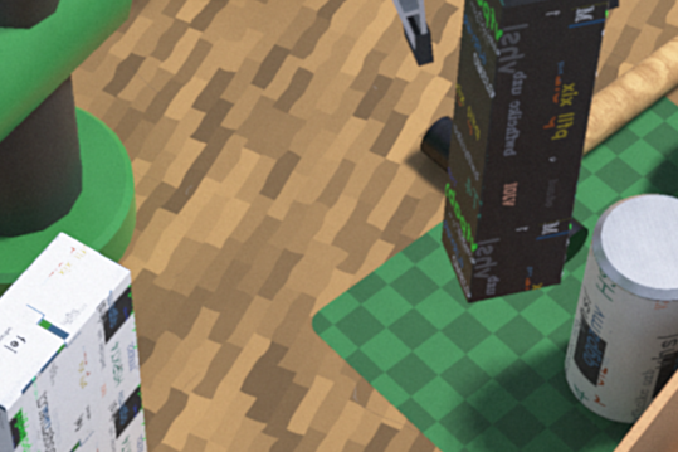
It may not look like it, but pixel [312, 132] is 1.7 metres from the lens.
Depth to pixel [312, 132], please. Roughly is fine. 1.7 metres.
